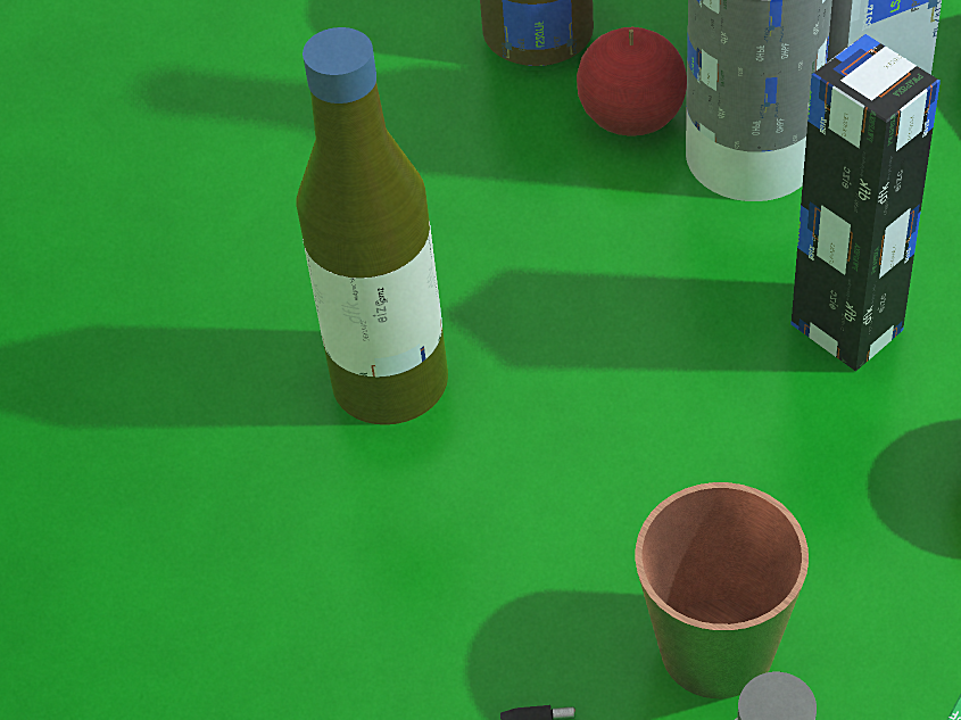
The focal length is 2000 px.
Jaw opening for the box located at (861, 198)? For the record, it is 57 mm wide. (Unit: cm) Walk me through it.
True size ~ 5.7 cm (from the question)
No estimate is needed, so the answer is 5.7 cm.
